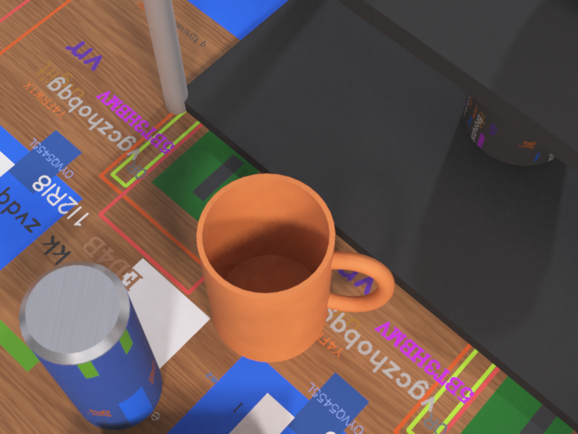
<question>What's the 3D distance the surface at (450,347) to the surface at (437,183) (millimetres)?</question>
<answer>110 mm.</answer>
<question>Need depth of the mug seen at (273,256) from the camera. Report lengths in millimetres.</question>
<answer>590 mm.</answer>
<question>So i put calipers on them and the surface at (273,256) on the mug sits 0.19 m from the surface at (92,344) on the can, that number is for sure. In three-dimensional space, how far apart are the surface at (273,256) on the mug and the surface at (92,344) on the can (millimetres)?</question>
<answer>190 mm.</answer>
